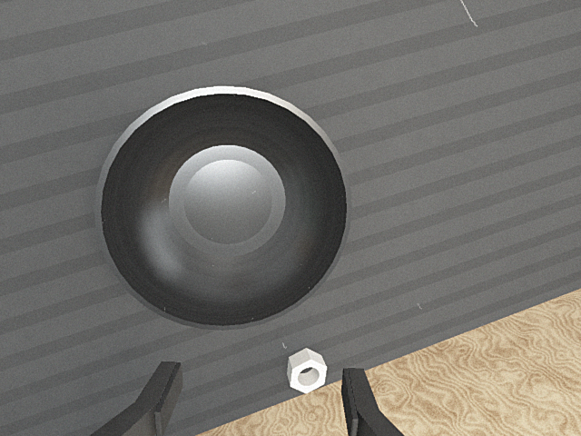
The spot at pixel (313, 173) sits 21.5 cm from the camera.
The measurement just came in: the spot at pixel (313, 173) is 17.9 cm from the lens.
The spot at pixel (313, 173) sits 17.9 cm from the camera.
